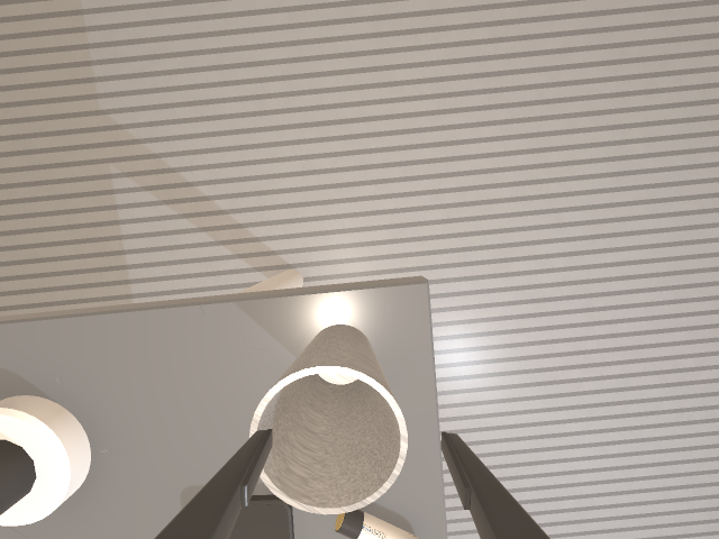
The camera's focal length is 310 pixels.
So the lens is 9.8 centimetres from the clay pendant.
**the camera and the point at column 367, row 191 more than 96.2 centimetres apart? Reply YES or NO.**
YES

